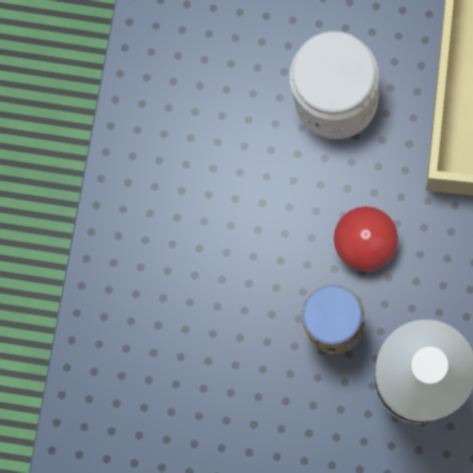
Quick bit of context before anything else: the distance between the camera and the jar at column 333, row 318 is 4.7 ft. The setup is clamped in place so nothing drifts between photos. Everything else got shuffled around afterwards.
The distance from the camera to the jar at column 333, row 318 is 4.7 ft.
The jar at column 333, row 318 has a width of 0.2 ft.
